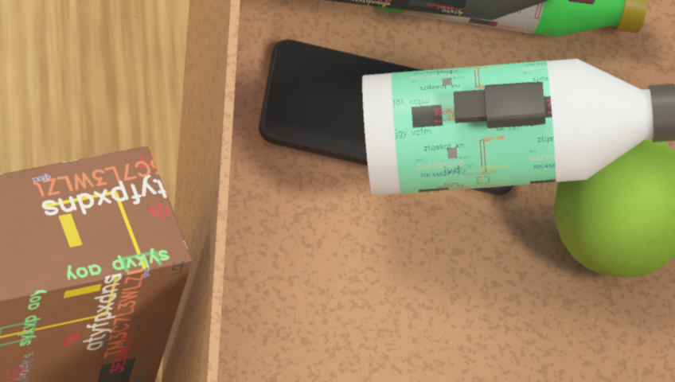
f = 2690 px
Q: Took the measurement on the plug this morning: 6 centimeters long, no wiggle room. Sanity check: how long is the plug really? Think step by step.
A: Physical size = 6.0 cm (from the question)
So the length is 6.0 cm.
